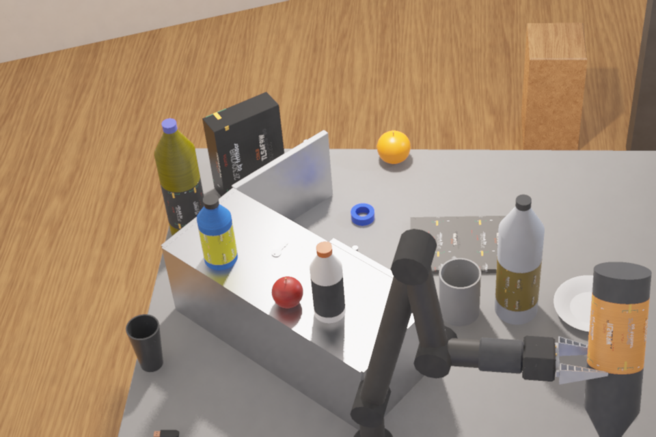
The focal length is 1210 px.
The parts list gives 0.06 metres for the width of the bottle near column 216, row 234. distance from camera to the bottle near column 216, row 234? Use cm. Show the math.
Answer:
True size = 6.0 cm (from the question)
Edges: (199, 235), (233, 228)
Size in the image = √((233 − 199)² + (235 − 228)²) = 35 px
Distance = focal length × true size / size in the image = 1210 × 6.0 / 35 = 207.4 cm
